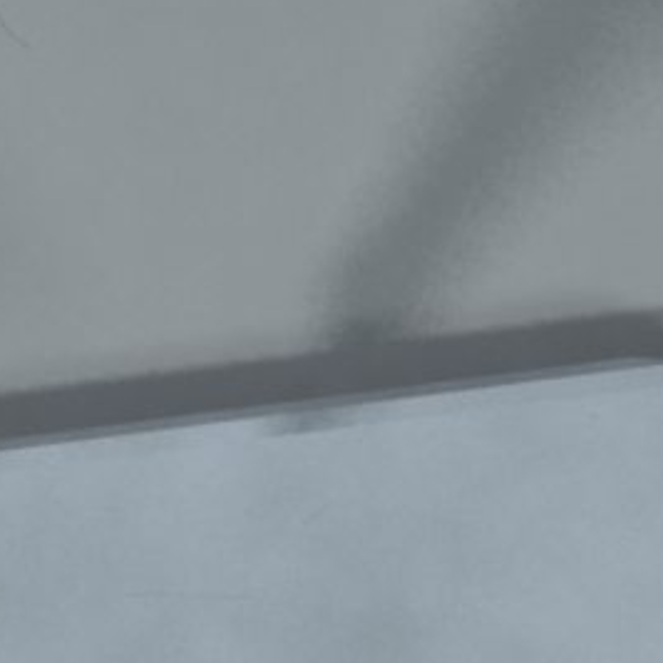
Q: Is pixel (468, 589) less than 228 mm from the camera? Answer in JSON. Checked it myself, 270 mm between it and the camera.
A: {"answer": false}
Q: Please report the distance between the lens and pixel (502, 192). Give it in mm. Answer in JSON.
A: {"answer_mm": 269}
